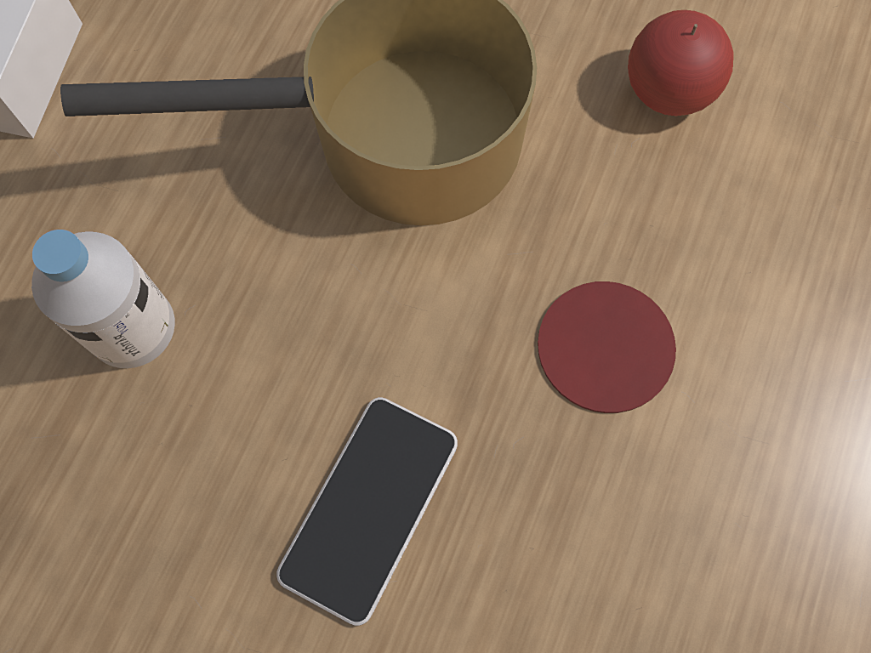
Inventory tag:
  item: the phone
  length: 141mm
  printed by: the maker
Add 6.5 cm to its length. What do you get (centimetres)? It works out to 20.6 cm.
